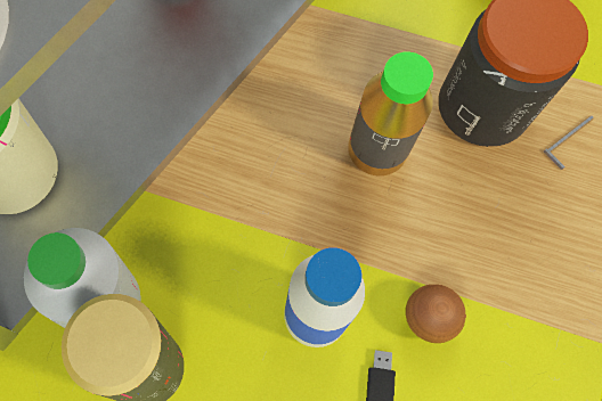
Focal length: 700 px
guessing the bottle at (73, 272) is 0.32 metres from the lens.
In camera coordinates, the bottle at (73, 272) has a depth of 0.39 metres.
